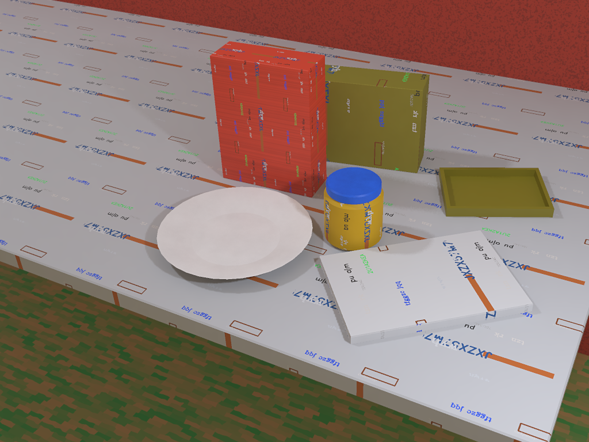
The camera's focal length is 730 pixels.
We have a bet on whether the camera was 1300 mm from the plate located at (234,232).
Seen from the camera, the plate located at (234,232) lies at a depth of 1097 mm.
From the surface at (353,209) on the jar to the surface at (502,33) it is 670 mm.
